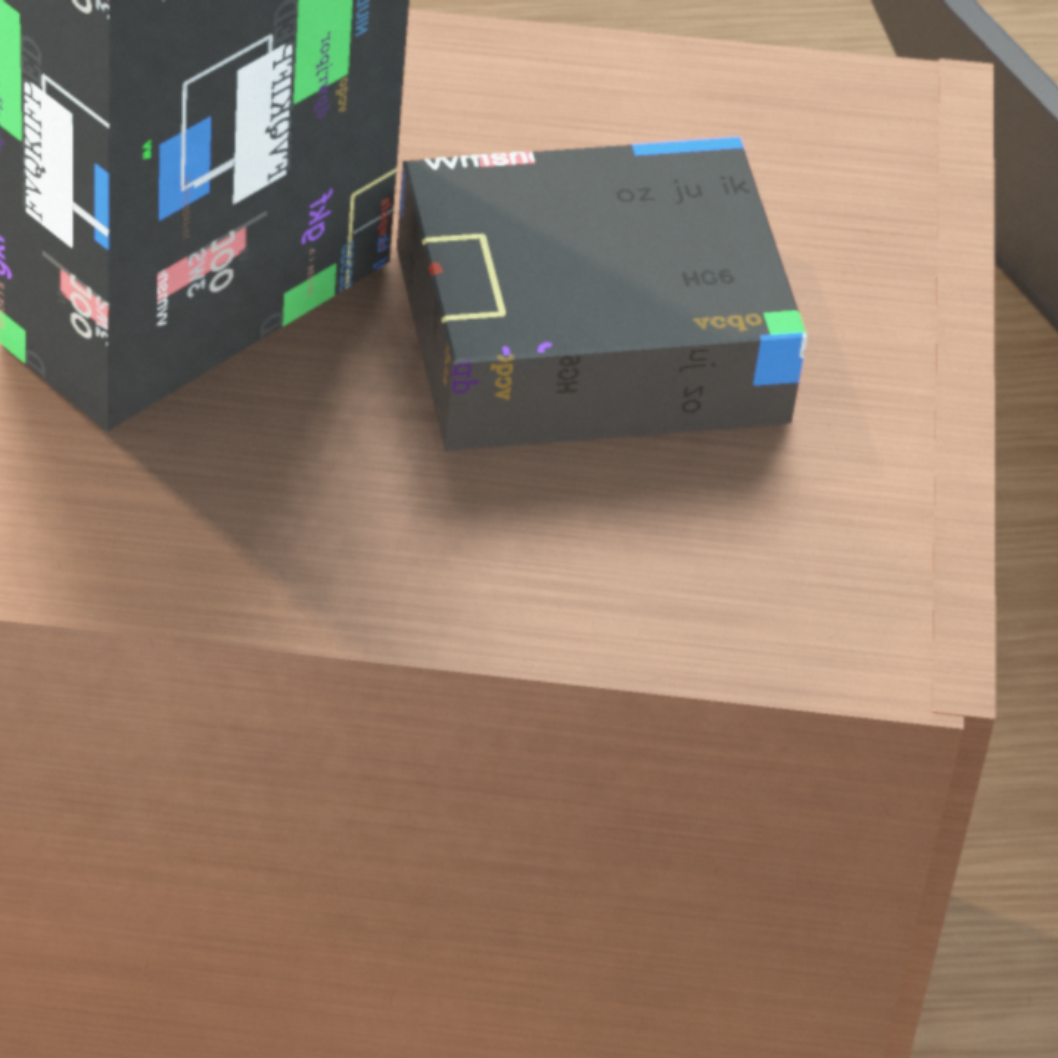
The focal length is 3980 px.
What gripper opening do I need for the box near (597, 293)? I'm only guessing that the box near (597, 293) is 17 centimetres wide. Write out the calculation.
Distance: about 91.3 cm
Endpoints: (410, 306), (787, 277)
Size in the image = sqrt((787 - 410)^2 + (306 - 277)^2) = 378 px
Real size = distance * size in the image / focal length = 91.3 * 378 / 3980 = 8.7 cm
